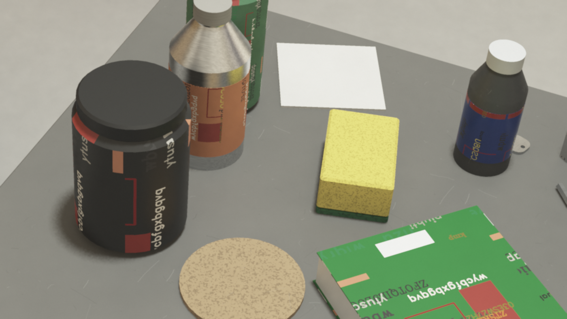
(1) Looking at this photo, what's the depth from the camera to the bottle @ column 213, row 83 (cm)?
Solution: 99.5 cm
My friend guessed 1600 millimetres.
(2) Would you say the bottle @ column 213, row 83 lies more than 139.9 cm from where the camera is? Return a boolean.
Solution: False
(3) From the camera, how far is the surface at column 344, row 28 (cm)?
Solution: 272.1 cm
